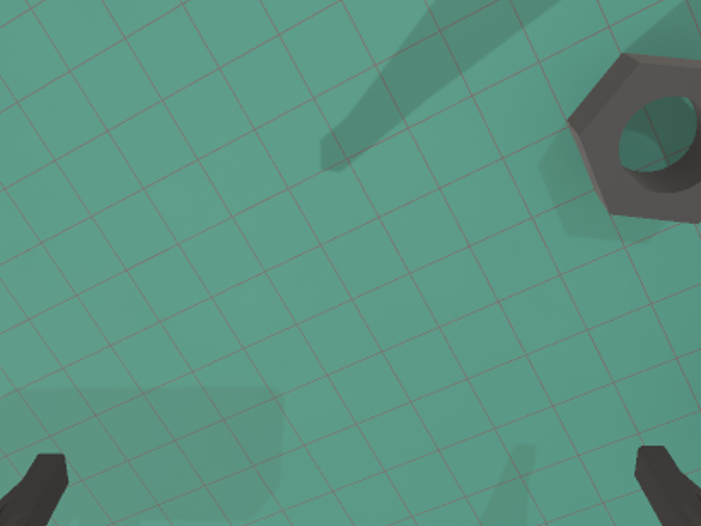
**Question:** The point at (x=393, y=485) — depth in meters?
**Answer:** That's 0.219 m.

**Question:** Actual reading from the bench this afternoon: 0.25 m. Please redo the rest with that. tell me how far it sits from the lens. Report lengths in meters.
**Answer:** According to the information above, 0.25 m.

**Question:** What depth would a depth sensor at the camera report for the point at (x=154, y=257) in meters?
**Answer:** The depth is 0.229 m.

